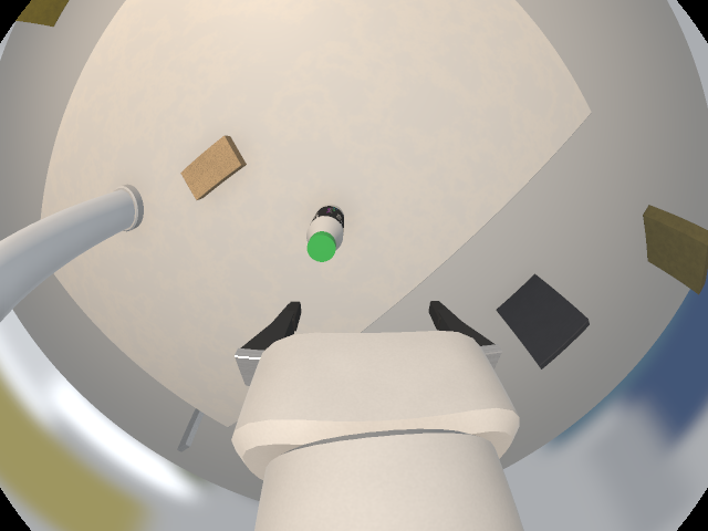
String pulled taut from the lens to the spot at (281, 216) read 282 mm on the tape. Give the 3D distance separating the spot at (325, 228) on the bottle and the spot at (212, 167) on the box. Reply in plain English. It comes to 155 mm.
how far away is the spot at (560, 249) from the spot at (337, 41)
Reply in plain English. 1117 mm
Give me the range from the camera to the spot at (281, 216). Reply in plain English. The depth is 282 mm.
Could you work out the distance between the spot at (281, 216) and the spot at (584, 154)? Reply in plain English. I get 1163 mm.
